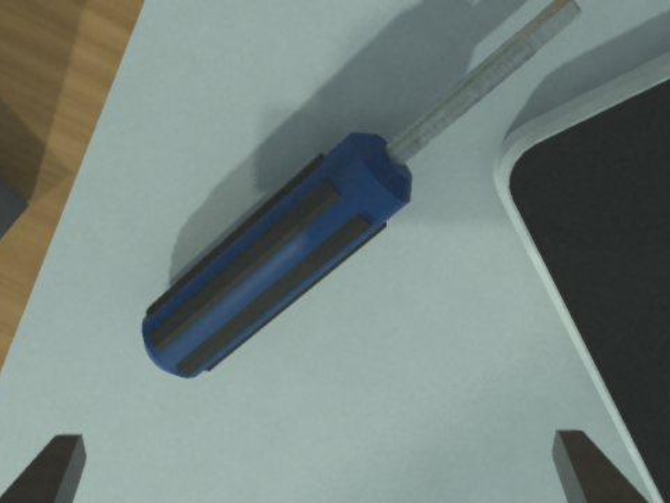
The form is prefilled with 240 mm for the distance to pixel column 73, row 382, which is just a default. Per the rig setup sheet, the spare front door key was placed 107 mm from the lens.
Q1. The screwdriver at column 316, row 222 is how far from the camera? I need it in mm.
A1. 145 mm

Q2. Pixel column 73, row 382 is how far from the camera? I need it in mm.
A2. 186 mm

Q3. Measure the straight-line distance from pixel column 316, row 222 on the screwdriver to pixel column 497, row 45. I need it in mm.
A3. 47 mm

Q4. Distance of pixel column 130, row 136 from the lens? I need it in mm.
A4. 156 mm

